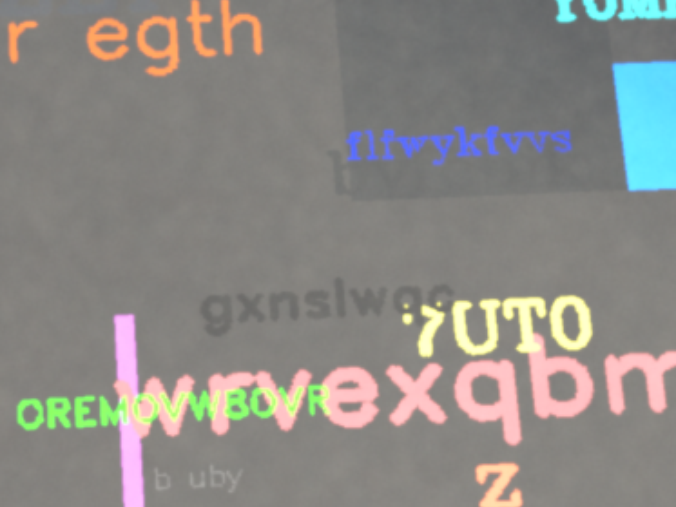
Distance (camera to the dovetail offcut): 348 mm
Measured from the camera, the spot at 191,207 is 480 mm away.
